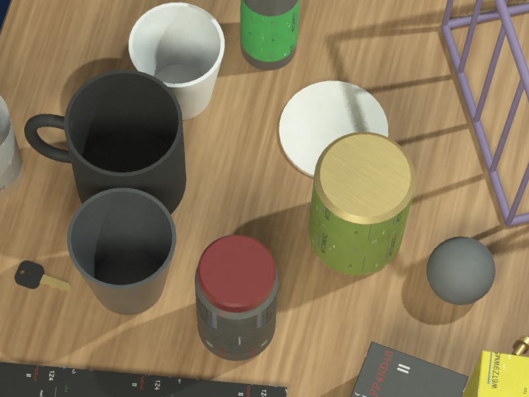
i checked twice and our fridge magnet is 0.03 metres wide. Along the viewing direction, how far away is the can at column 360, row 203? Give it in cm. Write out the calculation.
True size ≈ 7.1 cm
Endpoints: (312, 194), (408, 212)
Size in the image = √((408 − 312)² + (212 − 194)²) = 98 px
Focal length ≈ 1670 px
Depth = focal length × true size ÷ size in the image = 1670 × 7.1 ÷ 98 = 121.0 cm
